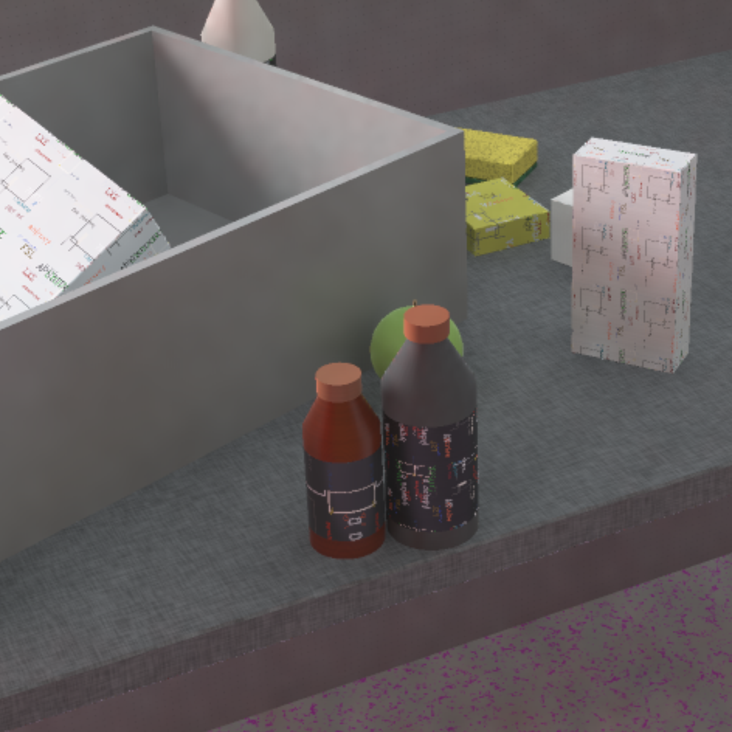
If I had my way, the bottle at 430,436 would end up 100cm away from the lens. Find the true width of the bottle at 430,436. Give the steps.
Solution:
Depth ≈ 121.6 cm
Endpoints: (383, 429), (476, 425)
Apparent size = √((476 − 383)² + (429 − 425)²) = 93 px
Focal length ≈ 1830 px
Real size = depth × apparent size / focal length = 121.6 × 93 / 1830 = 6.2 cm
